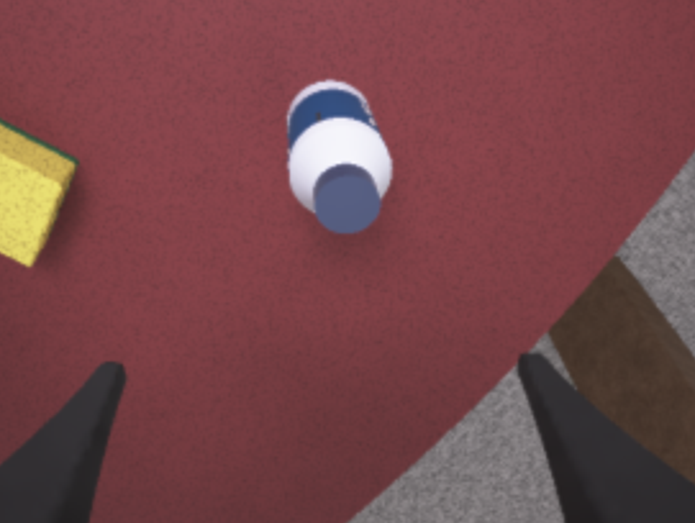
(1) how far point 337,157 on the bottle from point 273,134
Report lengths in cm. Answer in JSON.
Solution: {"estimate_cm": 9.6}
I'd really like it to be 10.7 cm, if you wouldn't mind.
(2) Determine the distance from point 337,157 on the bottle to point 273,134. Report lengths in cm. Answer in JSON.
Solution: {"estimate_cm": 9.6}
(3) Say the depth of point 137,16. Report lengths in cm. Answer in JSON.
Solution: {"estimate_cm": 28.8}
